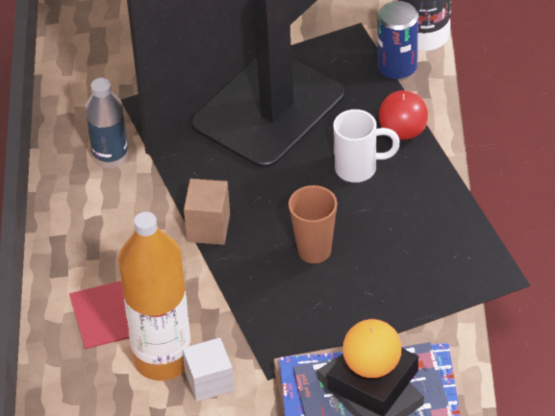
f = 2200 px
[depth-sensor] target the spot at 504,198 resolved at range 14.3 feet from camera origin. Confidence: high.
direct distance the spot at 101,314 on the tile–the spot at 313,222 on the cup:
1.2 feet
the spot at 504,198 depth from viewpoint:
14.3 feet
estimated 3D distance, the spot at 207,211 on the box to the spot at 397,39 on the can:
1.5 feet
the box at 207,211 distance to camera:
11.3 feet
